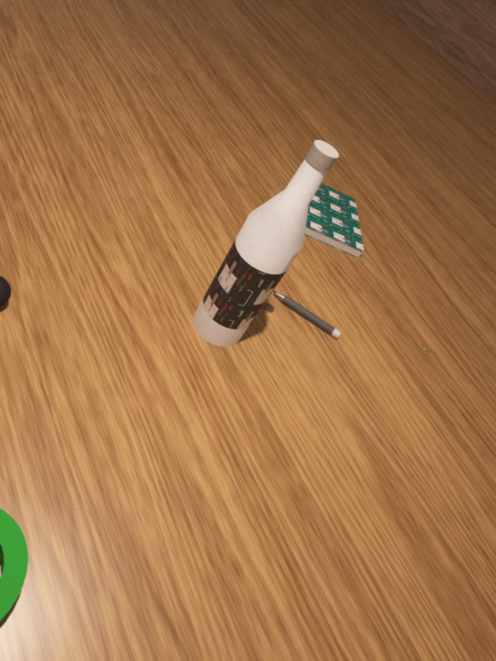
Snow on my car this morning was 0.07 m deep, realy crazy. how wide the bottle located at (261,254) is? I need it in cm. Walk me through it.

Distance ≈ 57.9 cm
Opposite edges: (243, 226), (294, 260)
Size in the image = √((294 - 243)² + (260 - 226)²) = 61 px
Focal length ≈ 490 px
Physical size = distance · size in the image / focal length = 57.9 · 61 / 490 = 7.2 cm
